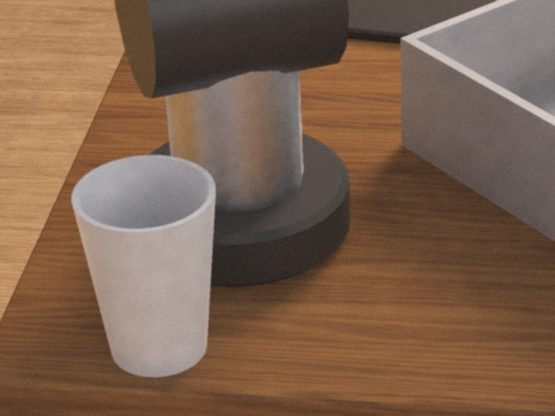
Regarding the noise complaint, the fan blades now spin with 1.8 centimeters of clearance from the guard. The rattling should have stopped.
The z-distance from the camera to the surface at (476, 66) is 112.2 centimeters.
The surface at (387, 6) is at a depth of 126.5 centimeters.
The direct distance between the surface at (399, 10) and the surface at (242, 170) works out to 31.4 centimeters.
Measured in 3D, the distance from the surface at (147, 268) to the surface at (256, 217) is 12.1 centimeters.
